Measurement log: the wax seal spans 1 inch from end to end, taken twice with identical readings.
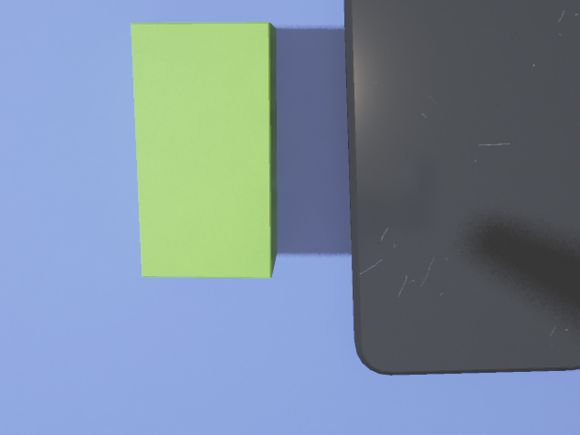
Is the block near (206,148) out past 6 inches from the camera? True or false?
true
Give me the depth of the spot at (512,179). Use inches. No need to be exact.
8 inches
